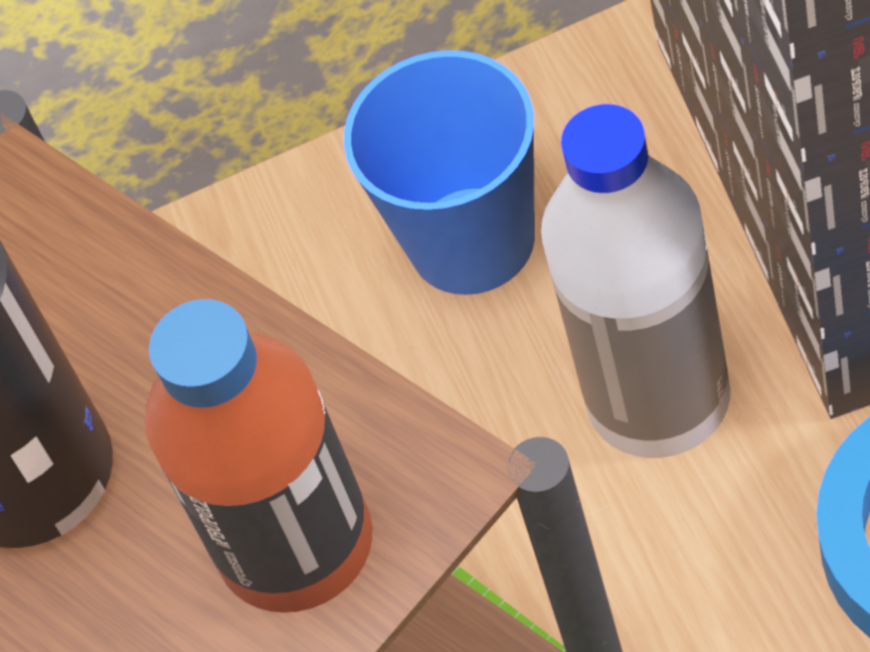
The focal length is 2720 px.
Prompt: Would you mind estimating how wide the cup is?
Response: 7.3 centimeters or so.

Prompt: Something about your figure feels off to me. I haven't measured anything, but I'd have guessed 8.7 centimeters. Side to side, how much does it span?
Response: Just about 7.3 centimeters.

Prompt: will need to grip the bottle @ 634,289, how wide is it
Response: I'd estimate 5.9 centimeters.

